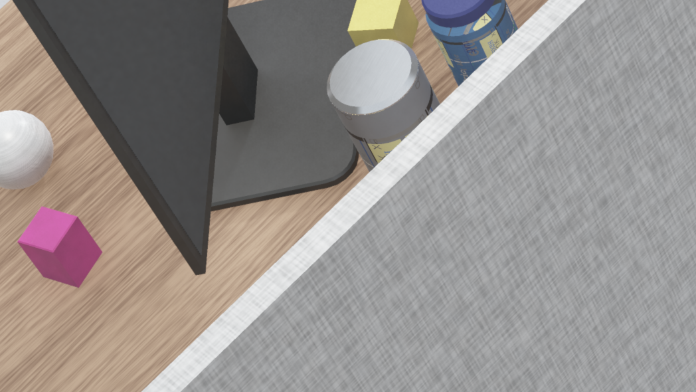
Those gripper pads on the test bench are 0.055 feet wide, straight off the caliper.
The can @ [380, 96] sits 6 feet from the camera.
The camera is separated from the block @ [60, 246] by 6 feet.
